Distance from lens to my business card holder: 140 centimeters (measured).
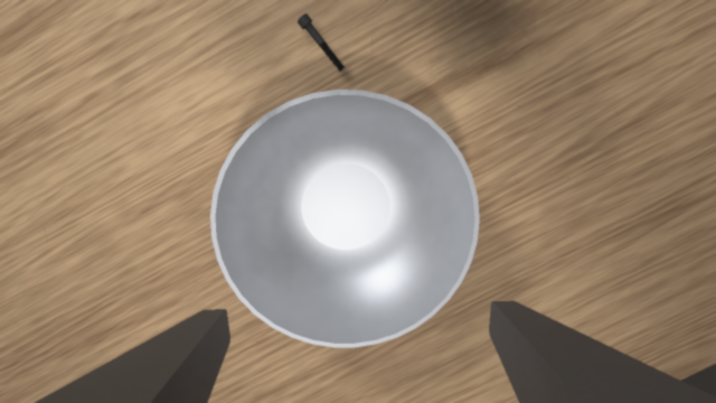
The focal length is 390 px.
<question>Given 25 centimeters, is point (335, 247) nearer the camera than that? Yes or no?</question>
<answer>No</answer>
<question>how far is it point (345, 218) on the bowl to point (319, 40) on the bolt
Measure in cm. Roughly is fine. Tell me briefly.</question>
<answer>They're about 13 centimeters apart.</answer>
